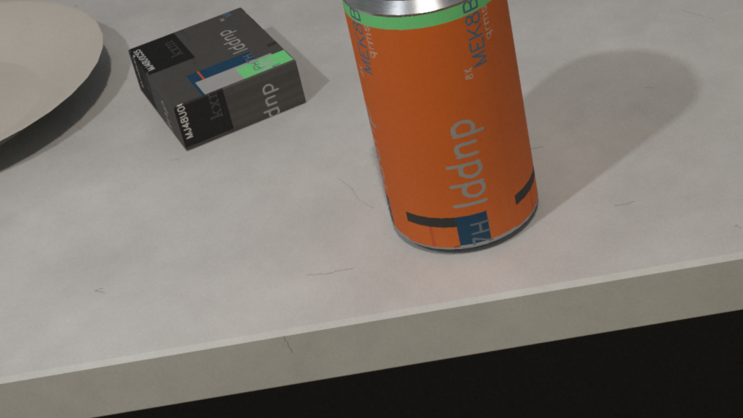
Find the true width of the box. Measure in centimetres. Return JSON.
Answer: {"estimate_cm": 7.8}
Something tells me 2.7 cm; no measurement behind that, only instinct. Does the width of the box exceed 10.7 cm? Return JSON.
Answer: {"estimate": false}
